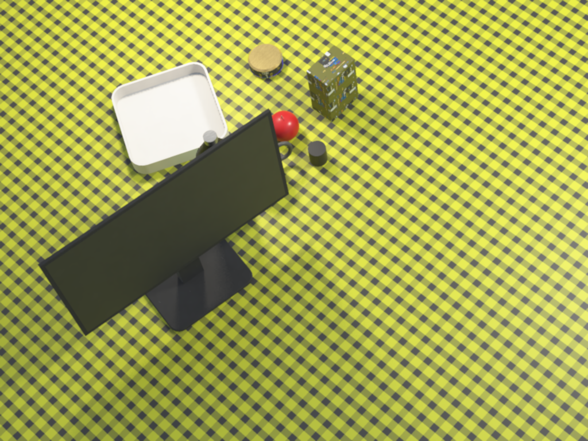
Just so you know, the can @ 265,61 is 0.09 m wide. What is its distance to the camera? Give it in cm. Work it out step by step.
True span ~ 9.0 cm (from the question)
Endpoints: (248, 60), (282, 60)
Span in the image = 282 - 248 = 34 px
Focal length ~ 1190 px
Distance = focal length * true span / span in the image = 1190 * 9.0 / 34 = 315.0 cm
